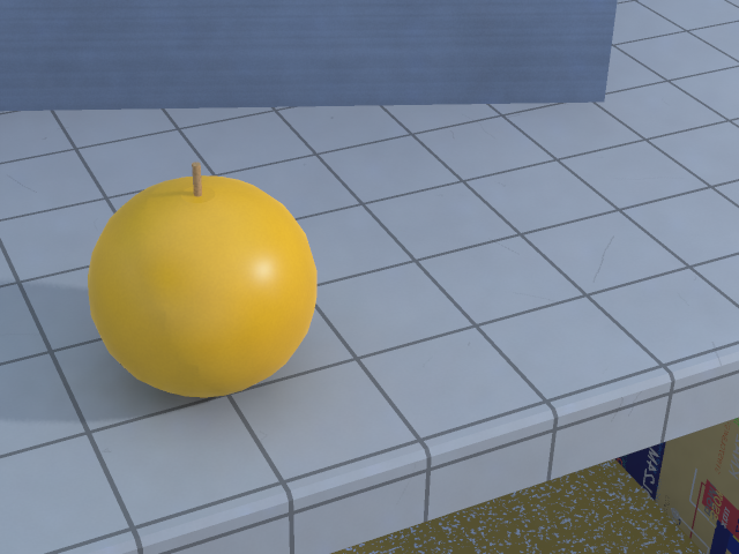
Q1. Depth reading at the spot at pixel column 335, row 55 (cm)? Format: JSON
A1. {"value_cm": 56.7}

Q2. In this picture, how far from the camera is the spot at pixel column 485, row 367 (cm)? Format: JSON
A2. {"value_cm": 42.4}

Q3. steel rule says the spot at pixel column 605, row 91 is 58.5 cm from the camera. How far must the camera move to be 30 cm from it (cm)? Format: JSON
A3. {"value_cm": 28.5}

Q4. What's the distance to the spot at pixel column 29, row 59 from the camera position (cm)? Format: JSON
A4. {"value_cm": 55.8}

